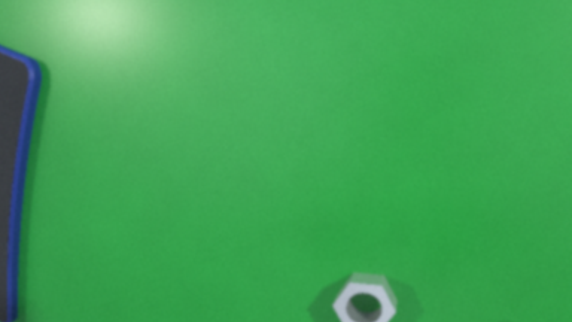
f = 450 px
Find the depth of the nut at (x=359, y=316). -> I'd estimate 158 millimetres.
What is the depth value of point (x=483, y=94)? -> 141 millimetres, roughly.
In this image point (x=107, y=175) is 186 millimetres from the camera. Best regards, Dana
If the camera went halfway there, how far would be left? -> Going by the figure you gave, it's 93 millimetres.
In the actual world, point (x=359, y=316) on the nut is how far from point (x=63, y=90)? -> It comes to 158 millimetres.
